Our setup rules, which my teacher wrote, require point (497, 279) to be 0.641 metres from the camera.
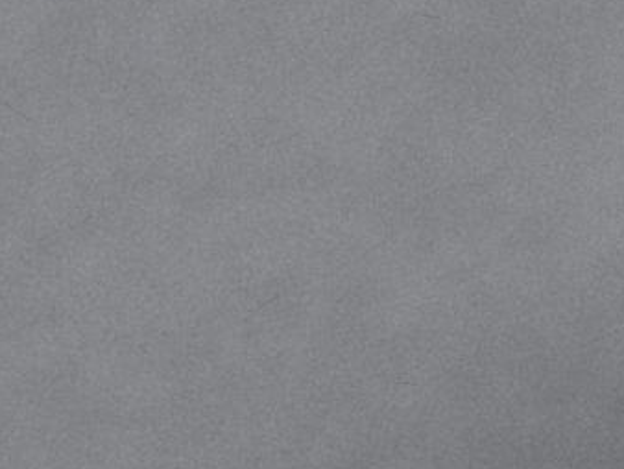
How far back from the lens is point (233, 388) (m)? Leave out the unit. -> 0.486
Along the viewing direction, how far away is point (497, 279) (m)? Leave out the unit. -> 0.494
